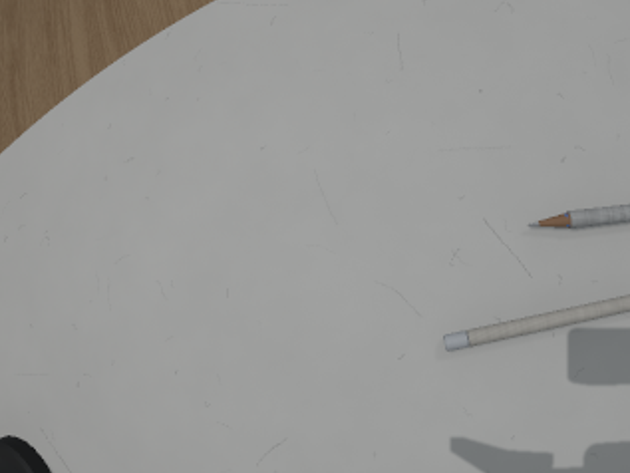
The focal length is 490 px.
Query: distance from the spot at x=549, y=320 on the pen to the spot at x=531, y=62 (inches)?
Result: About 5.9 in
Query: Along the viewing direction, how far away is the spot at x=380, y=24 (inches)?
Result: About 11 in
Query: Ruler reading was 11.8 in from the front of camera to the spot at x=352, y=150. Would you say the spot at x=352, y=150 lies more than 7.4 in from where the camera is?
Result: Yes
